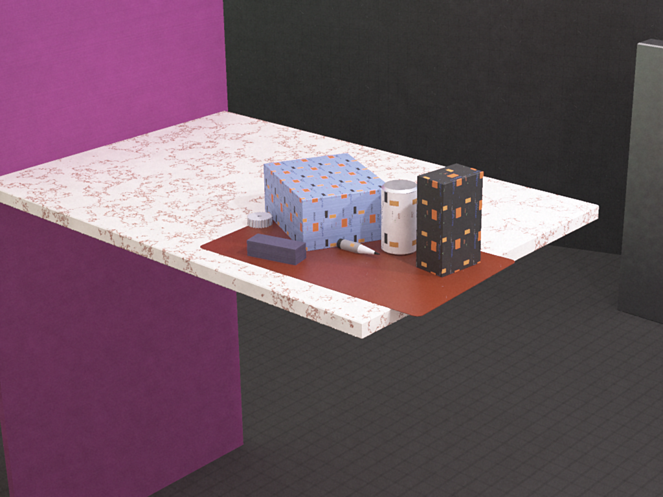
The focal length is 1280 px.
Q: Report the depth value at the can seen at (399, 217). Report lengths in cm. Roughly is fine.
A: 222 centimeters
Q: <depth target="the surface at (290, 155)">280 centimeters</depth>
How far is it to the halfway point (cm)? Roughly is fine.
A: 140 centimeters
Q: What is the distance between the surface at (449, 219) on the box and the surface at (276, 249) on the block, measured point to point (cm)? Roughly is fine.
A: 31 centimeters
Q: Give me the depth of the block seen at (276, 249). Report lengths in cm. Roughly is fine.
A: 223 centimeters
